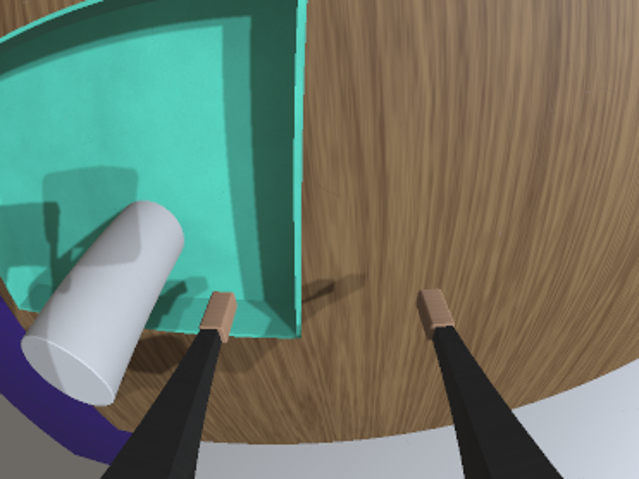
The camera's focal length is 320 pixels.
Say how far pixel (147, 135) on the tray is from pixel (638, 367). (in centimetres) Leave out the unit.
91.5
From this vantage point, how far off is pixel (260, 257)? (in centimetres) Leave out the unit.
16
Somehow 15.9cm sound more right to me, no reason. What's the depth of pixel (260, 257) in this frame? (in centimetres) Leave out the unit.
16
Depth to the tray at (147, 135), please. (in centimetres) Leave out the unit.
12.4
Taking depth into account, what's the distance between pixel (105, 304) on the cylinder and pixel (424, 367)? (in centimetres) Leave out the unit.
21.6
